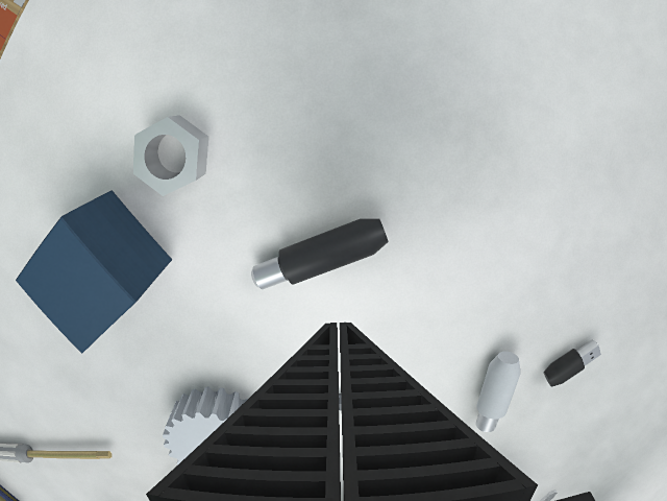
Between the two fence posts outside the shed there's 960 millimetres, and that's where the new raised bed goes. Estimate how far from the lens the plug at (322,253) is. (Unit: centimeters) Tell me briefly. Relative to the camera, the plug at (322,253) sits at a depth of 15cm.
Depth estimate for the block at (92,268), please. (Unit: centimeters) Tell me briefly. The camera sees the block at (92,268) at a depth of 12.3cm.
